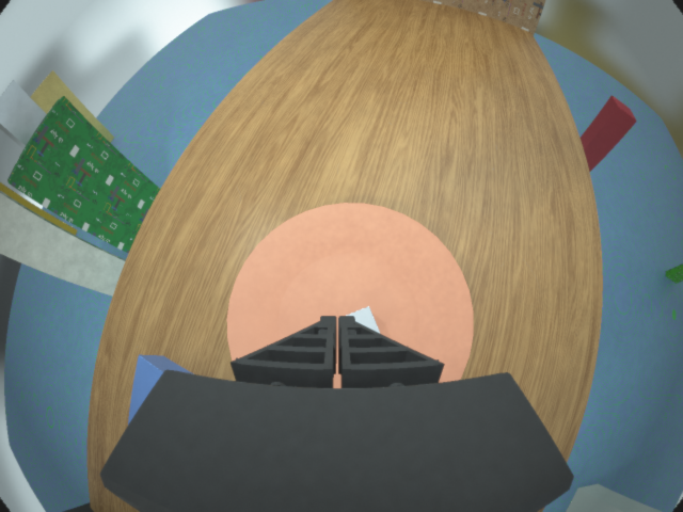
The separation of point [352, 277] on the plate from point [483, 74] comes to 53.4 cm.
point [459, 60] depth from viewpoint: 43.4 cm
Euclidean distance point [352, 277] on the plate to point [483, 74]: 53.4 cm
